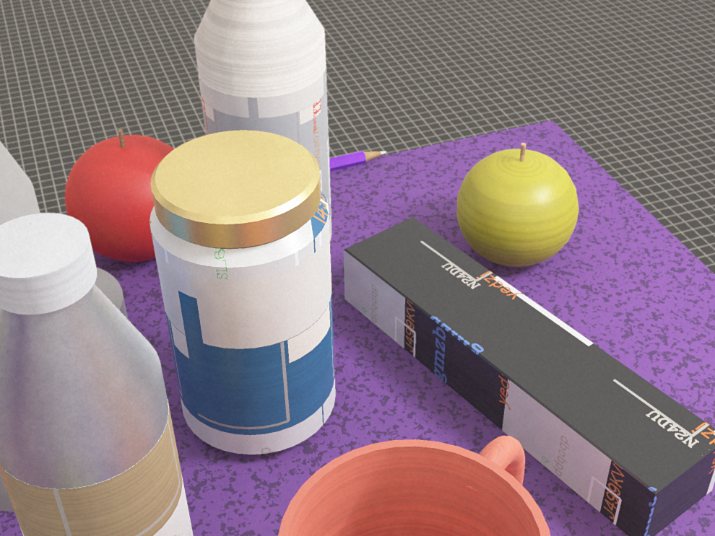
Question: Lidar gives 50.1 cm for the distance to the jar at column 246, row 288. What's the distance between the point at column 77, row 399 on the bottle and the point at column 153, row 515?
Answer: 7.9 cm

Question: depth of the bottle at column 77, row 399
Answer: The camera is 37.7 cm from the bottle at column 77, row 399.

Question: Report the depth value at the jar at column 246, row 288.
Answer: According to the information above, 50.1 cm.

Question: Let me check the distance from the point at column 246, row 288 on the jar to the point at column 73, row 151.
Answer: 219 cm

